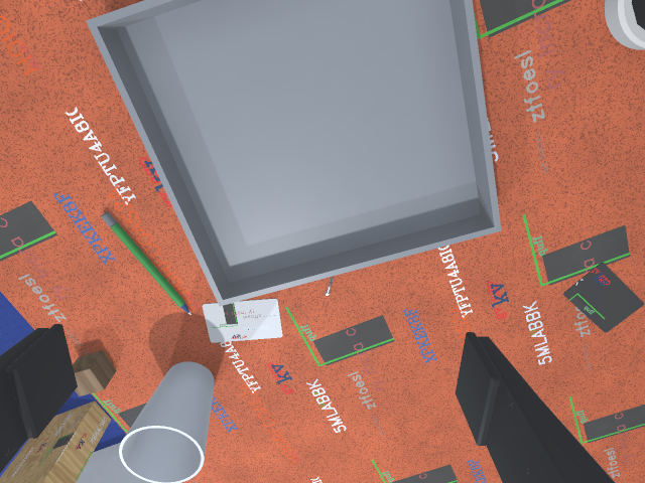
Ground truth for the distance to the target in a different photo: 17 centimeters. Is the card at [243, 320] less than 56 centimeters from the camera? Yes
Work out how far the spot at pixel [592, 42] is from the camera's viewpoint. It's roughly 37 centimeters from the lens.
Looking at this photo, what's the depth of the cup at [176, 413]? Somewhere near 42 centimeters.
